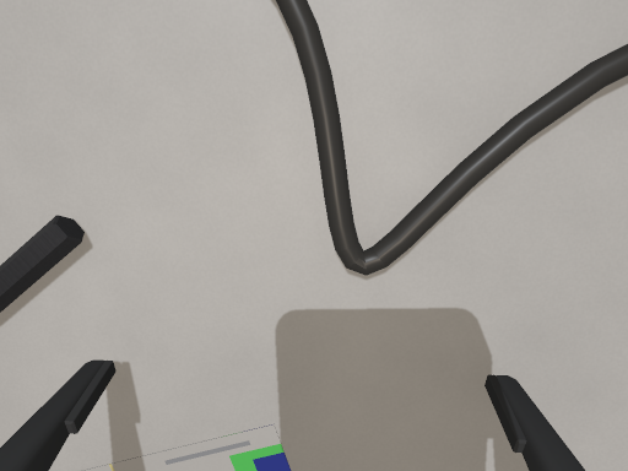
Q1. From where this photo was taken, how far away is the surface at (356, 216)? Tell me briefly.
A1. It's roughly 101 mm from the lens.

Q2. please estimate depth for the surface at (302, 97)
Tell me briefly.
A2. About 96 mm from the camera.

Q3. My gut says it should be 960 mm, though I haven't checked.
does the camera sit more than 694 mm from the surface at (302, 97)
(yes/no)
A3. no

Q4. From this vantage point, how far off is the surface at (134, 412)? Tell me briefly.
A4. 117 mm.

